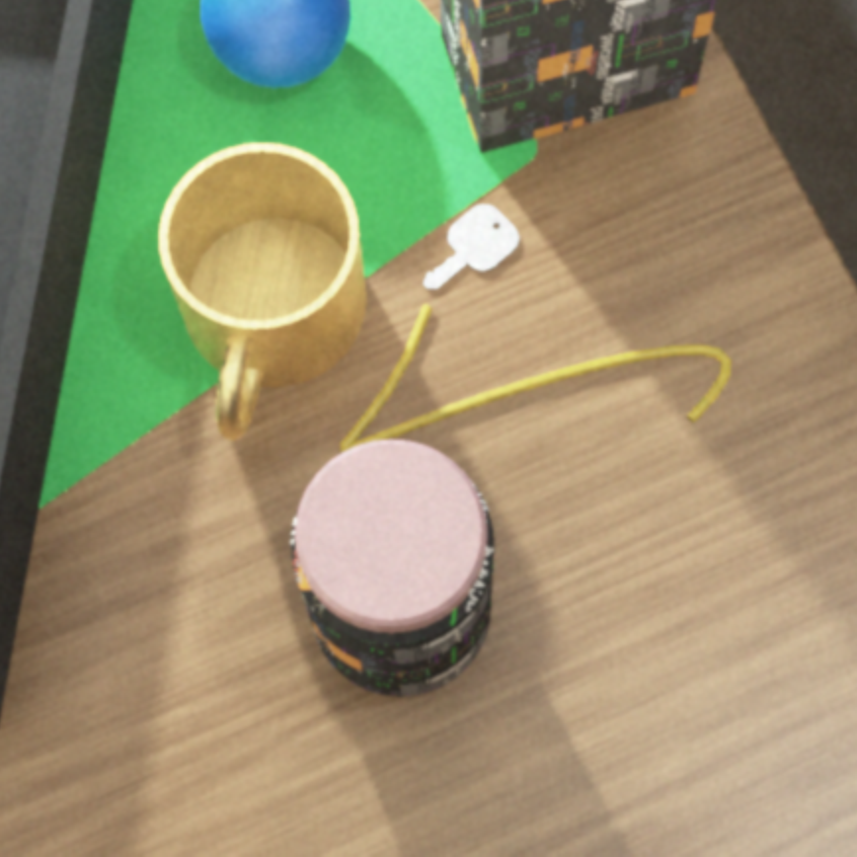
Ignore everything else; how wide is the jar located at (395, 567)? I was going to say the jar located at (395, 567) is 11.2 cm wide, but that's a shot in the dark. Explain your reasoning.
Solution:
Distance ≈ 78.4 cm
Edge pixels: (295, 568), (492, 568)
Size in the image = 492 - 295 = 197 px
Focal length ≈ 2150 px
Physical size = distance * size in the image / focal length = 78.4 * 197 / 2150 = 7.2 cm
